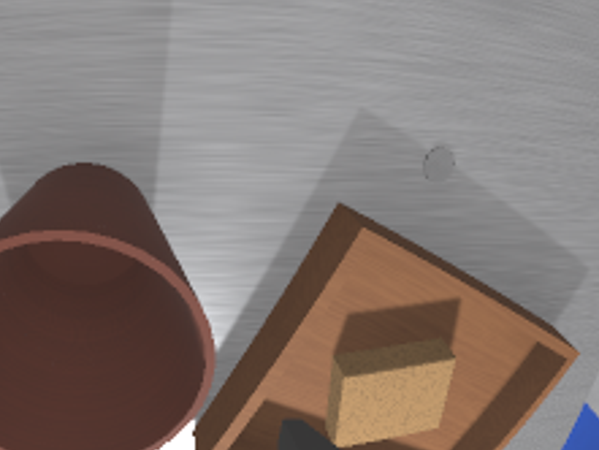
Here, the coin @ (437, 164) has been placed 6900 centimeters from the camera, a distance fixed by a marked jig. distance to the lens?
I think there's been a mix-up: it looks like 29.1 centimeters, not 6900 centimeters.
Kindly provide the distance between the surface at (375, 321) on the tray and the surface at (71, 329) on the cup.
16.6 centimeters
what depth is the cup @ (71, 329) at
22.9 centimeters
